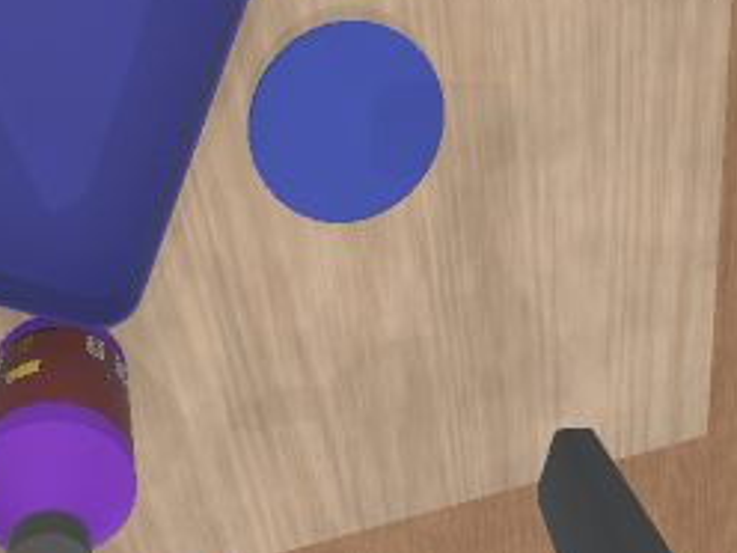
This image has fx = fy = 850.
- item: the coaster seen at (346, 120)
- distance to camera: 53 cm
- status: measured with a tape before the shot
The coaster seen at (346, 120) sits 53 cm from the camera.
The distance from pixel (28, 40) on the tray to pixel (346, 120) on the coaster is 19.1 cm.
